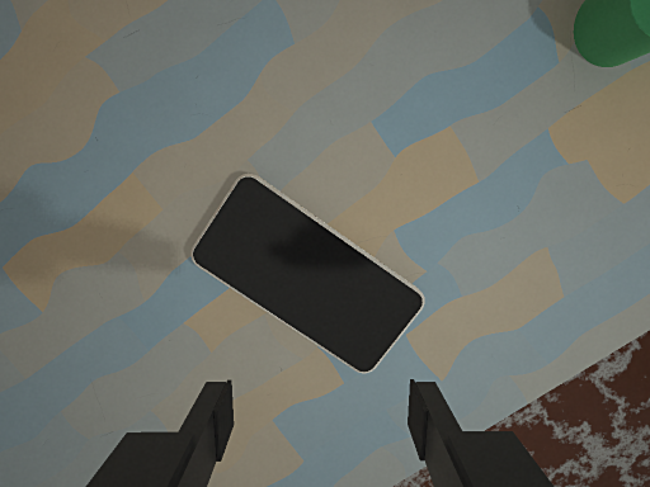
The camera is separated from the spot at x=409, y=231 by 22 cm.
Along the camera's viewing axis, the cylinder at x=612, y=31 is 18 cm out.
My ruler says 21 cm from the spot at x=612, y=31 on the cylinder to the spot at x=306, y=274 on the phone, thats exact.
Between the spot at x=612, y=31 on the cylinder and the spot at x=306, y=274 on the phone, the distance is 21 cm.
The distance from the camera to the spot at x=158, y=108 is 21 cm.
